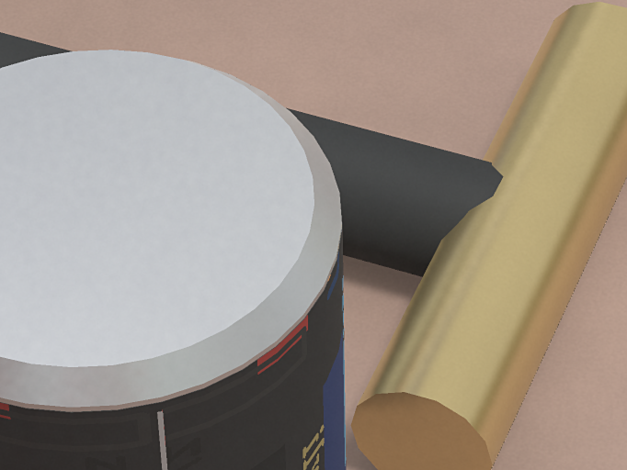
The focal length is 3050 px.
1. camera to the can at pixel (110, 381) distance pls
About 429 millimetres from the camera.
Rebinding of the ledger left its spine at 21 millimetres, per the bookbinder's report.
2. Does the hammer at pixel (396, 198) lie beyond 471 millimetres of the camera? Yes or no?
Yes.
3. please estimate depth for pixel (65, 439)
435 millimetres.
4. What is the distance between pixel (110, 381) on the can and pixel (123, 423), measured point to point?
Around 7 millimetres, point to point.
